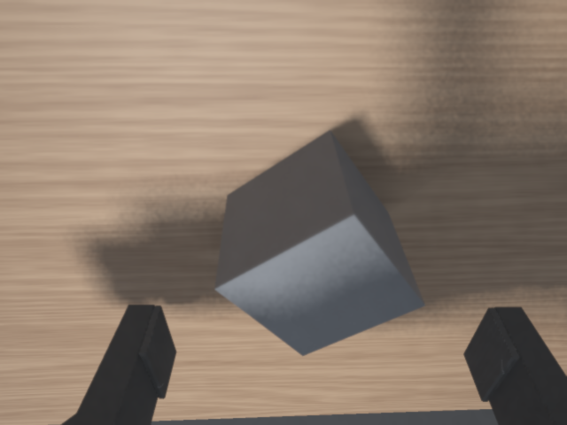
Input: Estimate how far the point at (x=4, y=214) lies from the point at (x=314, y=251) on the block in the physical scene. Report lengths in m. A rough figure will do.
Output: Around 0.09 metres
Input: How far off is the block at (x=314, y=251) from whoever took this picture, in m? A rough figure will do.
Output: Around 0.07 metres
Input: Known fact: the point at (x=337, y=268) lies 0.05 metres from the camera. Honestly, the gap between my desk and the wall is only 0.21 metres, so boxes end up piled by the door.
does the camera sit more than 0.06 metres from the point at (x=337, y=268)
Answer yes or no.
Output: No
